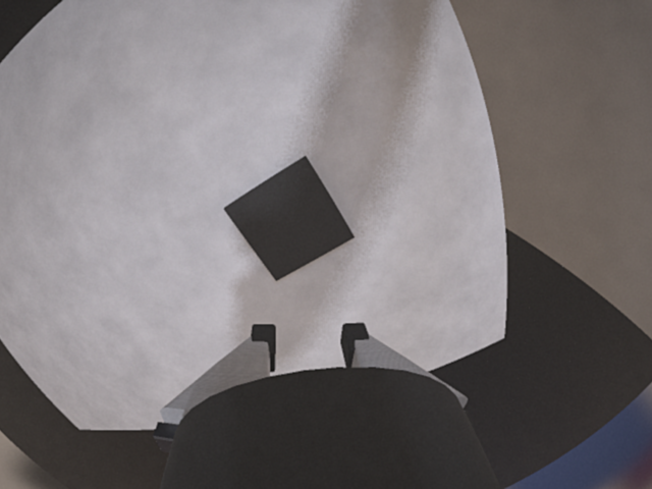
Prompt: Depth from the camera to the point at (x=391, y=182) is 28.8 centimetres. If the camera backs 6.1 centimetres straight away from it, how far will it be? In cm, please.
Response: 34.9 centimetres

